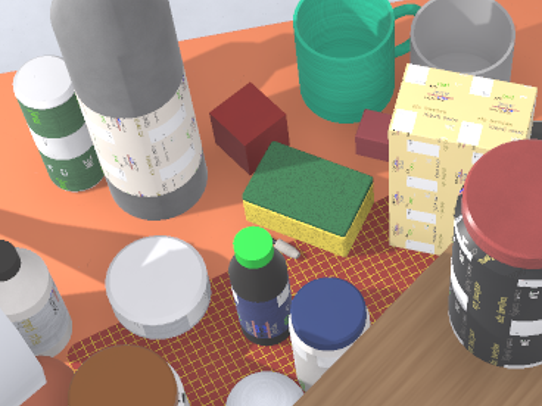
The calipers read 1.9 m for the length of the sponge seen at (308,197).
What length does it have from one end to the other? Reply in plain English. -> I think there's been a mix-up: it looks like 0.103 m, not 1.9 m.
